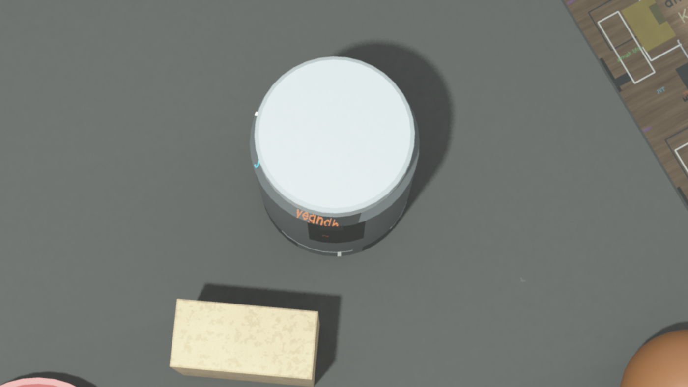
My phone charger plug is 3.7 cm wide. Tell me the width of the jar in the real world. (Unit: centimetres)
7.7 cm
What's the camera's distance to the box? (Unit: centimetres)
73.5 cm
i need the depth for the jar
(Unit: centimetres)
69.3 cm
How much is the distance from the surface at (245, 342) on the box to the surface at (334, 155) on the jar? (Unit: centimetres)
10.6 cm
